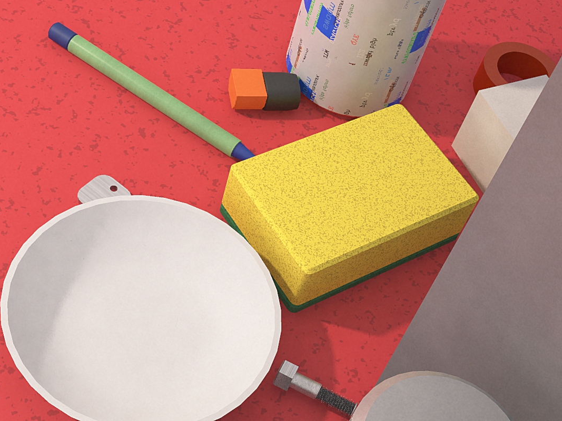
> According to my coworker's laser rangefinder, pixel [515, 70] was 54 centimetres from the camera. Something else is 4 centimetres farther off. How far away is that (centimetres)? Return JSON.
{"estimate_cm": 58}
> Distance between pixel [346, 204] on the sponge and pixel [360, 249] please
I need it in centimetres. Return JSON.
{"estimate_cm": 2.1}
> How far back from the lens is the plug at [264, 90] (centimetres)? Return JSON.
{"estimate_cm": 48.5}
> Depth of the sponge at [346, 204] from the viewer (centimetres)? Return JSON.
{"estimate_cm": 43.2}
